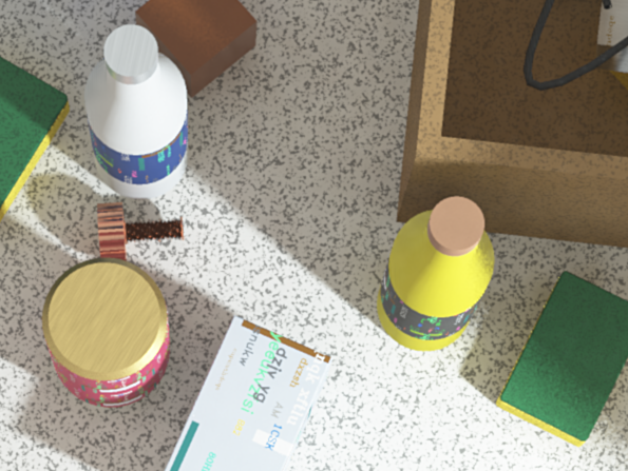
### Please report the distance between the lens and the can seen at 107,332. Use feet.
5.2 feet

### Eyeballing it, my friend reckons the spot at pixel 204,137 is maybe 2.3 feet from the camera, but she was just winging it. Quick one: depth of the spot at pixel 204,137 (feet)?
5.6 feet

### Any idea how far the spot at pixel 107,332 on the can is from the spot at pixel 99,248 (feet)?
0.3 feet

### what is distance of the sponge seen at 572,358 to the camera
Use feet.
5.5 feet

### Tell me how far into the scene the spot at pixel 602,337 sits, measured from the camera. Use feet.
5.5 feet

